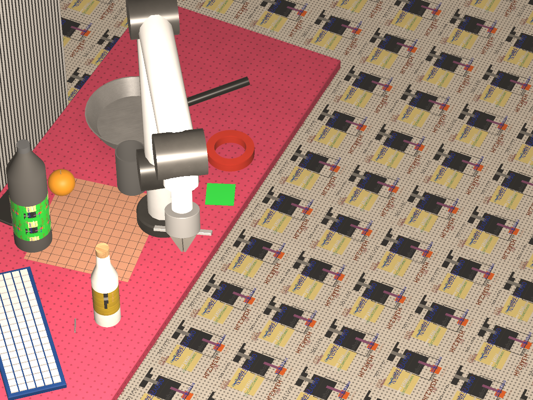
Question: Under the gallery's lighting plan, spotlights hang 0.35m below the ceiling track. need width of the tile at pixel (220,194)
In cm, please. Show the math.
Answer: Distance ~ 553.0 cm
Opposite edges: (206, 193), (234, 194)
Span in the image = sqrt((234 - 206)**2 + (194 - 193)**2) = 28 px
Focal length ~ 2360 px
Actual span = distance * span in the image / focal length = 553.0 * 28 / 2360 = 6.6 cm
